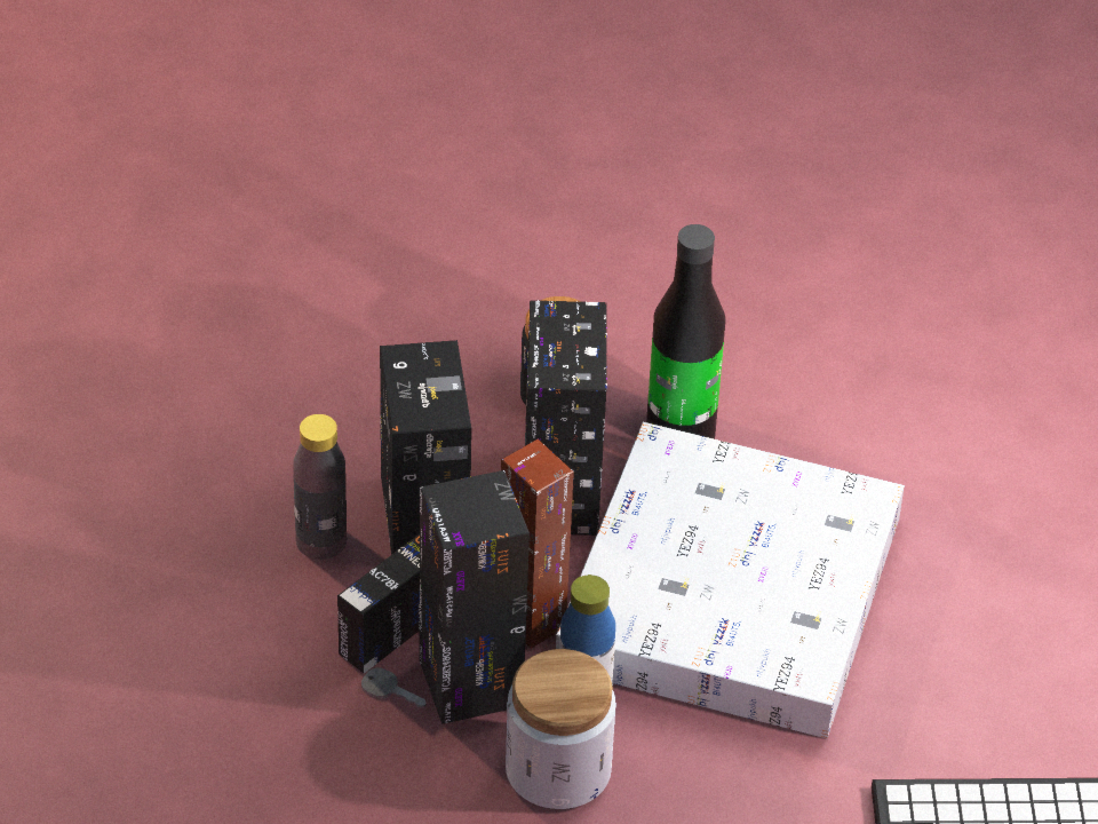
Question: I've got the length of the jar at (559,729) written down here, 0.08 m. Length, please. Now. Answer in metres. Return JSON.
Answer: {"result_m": 0.08}

